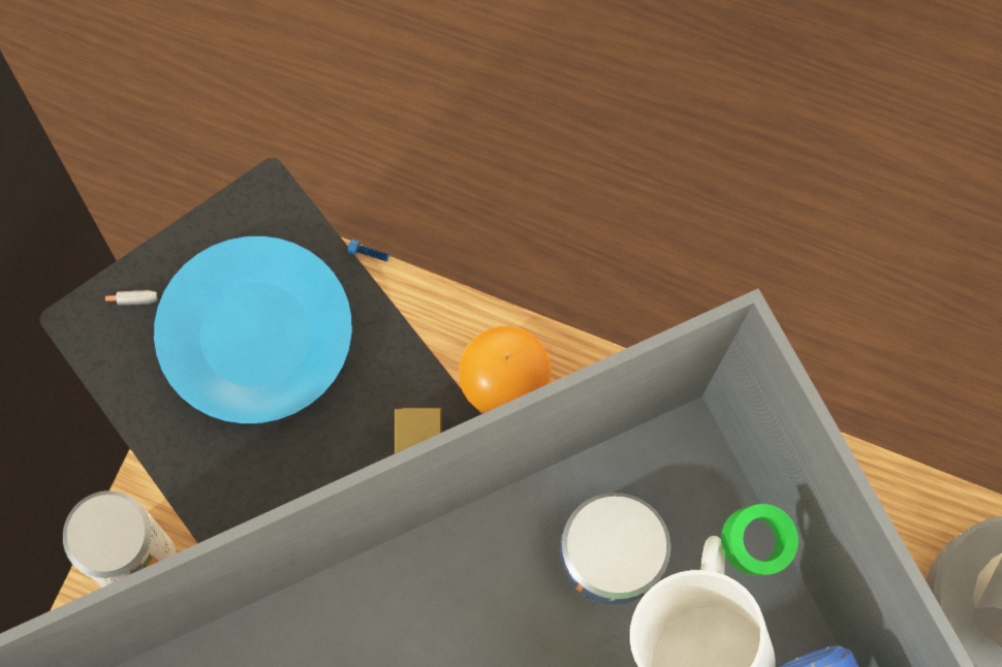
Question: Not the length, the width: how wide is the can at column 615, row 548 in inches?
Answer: 3.4

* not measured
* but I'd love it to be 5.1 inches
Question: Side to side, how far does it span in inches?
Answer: 3.4

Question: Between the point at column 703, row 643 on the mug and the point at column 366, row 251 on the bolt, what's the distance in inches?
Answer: 17.2

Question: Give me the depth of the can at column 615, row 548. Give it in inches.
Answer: 46.3

